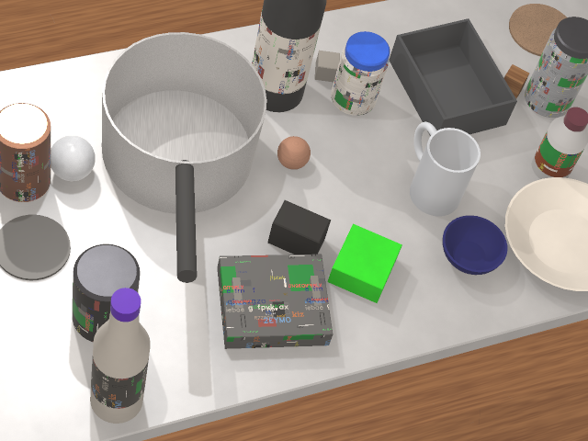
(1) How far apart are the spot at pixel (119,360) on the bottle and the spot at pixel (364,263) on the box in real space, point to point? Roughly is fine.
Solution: Around 0.4 m
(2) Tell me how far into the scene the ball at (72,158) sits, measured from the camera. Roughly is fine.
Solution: Around 1.7 m
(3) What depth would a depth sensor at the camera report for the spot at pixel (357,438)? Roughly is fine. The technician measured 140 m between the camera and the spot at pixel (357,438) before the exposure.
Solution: It looks closer to 2.4 m, so I'd double-check that 140 m.
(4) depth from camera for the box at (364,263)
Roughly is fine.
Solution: Around 1.7 m
